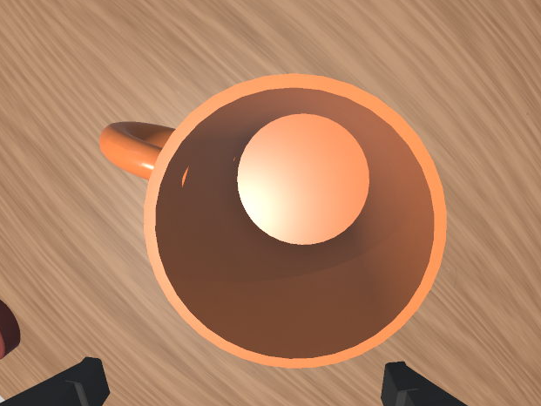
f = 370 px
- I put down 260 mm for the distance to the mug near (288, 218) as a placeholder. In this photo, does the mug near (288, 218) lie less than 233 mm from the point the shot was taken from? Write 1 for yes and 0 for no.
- 1
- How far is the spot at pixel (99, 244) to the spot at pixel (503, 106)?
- 237 mm
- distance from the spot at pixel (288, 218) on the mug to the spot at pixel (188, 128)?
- 108 mm
